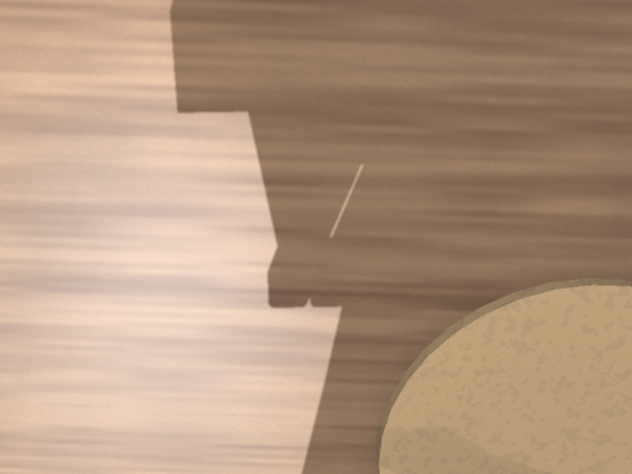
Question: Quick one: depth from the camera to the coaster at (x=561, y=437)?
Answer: Somewhere near 7.9 in.

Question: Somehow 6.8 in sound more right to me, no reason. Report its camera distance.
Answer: About 7.9 in.

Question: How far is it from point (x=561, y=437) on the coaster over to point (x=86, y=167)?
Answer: They're about 5.5 in apart.

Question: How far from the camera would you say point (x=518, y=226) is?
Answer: Close to 7.2 in.

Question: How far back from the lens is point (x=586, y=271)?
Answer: Point (x=586, y=271) sits about 7.4 in away.

